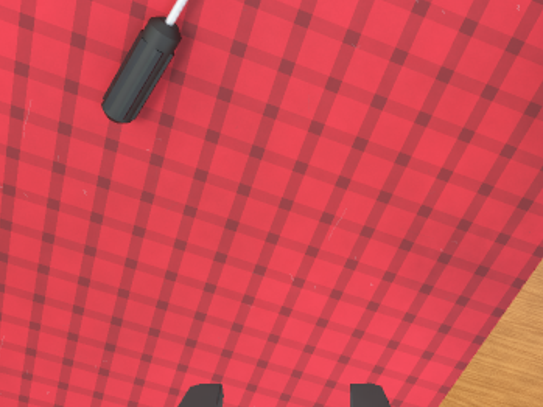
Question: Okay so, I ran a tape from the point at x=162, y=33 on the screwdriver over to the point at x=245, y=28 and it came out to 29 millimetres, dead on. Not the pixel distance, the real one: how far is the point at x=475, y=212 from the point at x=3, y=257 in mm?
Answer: 209 millimetres

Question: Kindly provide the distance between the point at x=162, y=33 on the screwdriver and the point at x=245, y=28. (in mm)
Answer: 29 millimetres

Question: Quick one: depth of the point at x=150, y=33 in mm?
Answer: 219 millimetres

